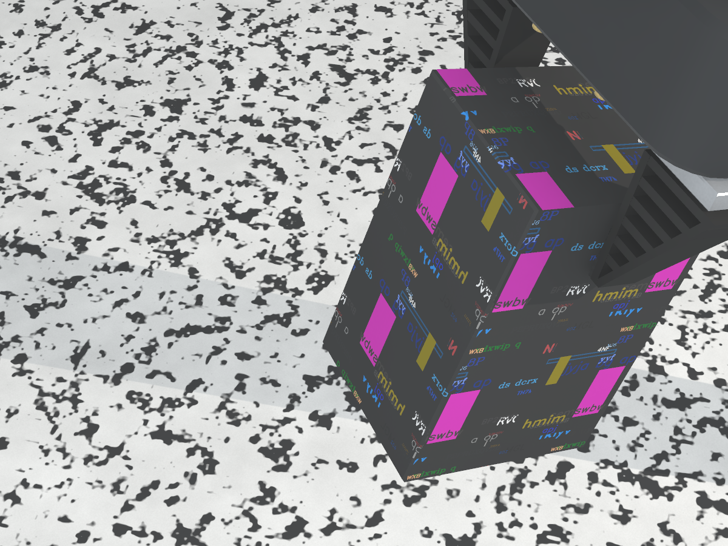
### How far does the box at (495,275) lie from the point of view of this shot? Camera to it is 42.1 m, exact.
About 42.1 centimeters, going by the photo. Is 42.1 m a typo?

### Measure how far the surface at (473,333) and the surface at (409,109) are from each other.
The distance is about 69.1 centimeters.

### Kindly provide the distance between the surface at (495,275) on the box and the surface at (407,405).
It comes to 6.8 centimeters.

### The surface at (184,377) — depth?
Roughly 90.4 centimeters.

